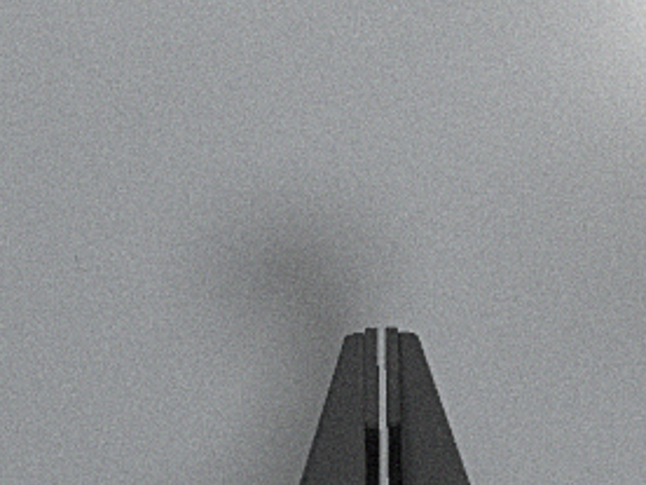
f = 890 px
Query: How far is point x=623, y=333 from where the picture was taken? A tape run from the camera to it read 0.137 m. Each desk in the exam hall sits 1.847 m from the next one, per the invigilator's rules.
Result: 0.137 m
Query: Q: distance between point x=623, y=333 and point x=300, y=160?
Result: 0.056 m
